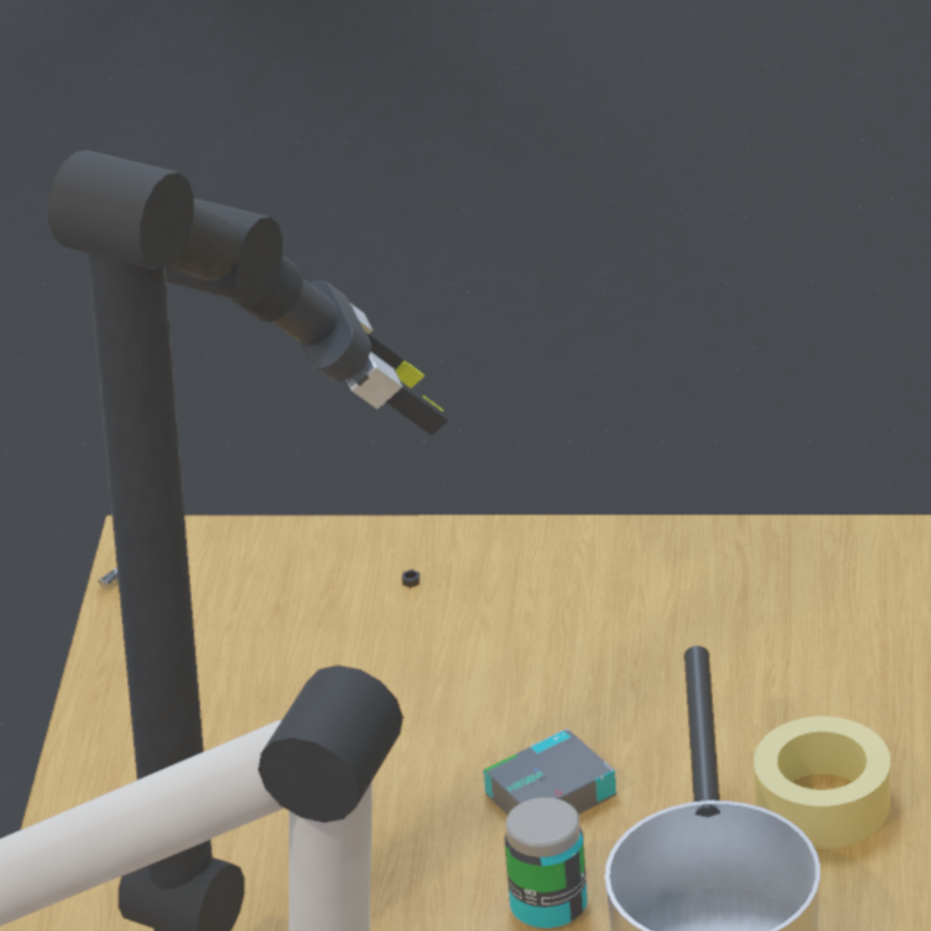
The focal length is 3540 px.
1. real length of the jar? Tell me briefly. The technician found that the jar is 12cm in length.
12cm end to end.
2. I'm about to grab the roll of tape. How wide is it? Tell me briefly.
13cm wide.
